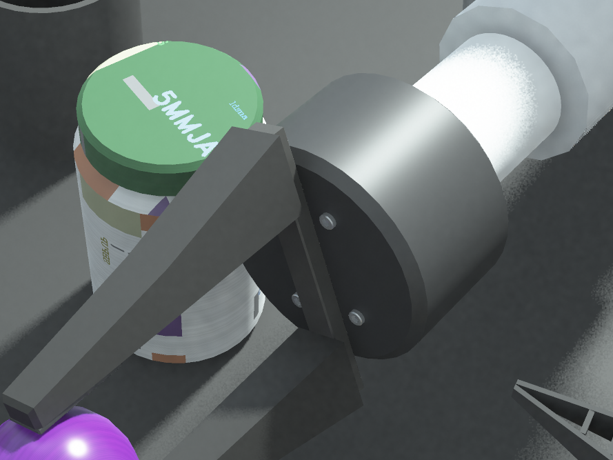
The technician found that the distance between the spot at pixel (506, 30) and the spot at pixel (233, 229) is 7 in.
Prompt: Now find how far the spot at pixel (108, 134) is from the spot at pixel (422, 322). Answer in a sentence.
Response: I get 7 in.

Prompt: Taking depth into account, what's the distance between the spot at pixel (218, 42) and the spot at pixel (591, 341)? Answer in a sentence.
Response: I get 12 in.

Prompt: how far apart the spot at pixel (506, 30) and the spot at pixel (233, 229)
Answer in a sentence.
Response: I get 7 in.

